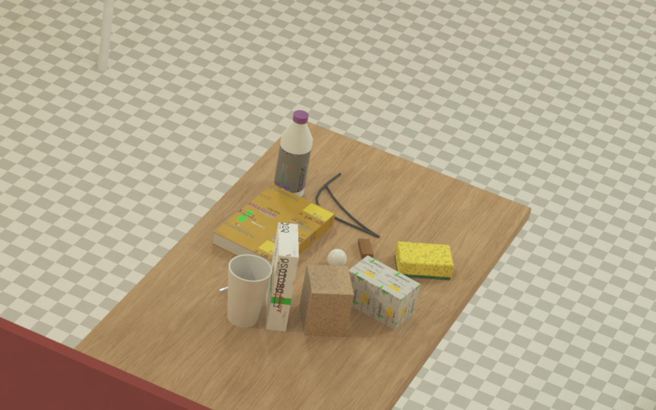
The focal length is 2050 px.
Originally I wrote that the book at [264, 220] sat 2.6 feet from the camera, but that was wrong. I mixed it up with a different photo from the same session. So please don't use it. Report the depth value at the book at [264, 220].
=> about 12.8 feet
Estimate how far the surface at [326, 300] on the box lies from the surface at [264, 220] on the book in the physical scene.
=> about 1 foot
